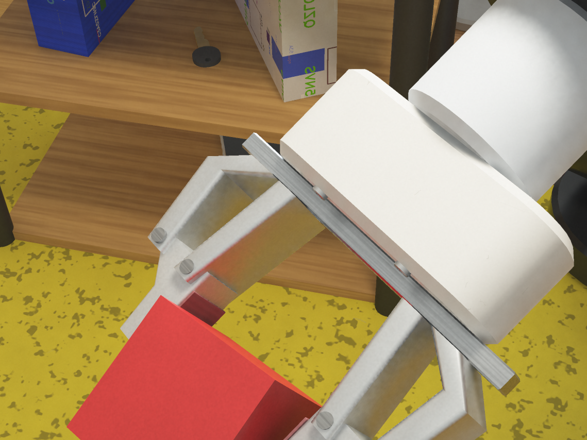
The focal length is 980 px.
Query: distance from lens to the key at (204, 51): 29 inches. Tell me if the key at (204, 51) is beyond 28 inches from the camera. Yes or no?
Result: Yes
